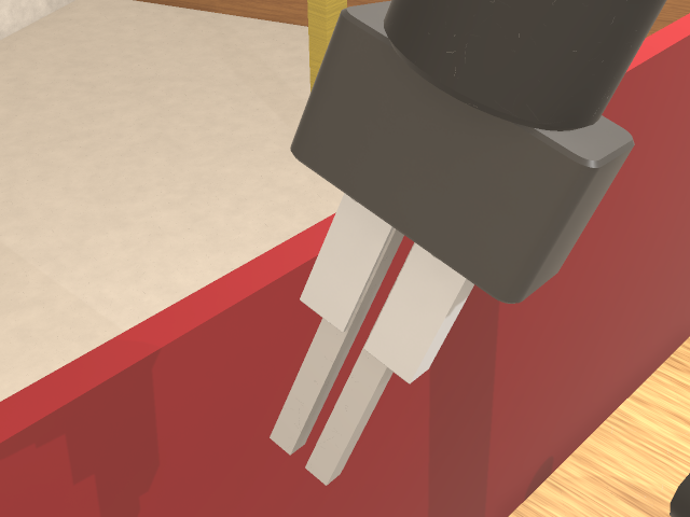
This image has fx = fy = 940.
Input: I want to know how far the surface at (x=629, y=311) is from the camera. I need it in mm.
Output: 804 millimeters
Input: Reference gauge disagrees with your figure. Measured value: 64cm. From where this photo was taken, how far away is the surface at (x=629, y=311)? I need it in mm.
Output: 640 millimeters
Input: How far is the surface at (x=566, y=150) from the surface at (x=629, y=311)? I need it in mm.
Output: 456 millimeters
